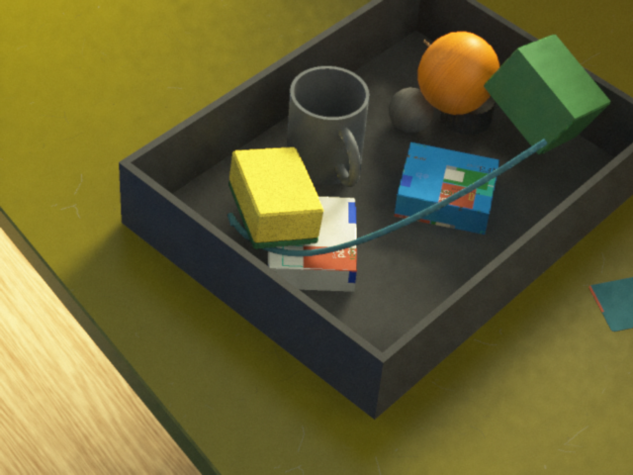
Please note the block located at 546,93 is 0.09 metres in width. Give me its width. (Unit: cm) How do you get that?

Physical span ≈ 9.0 cm, as given
There's nothing to calculate: the width is 9.0 cm.
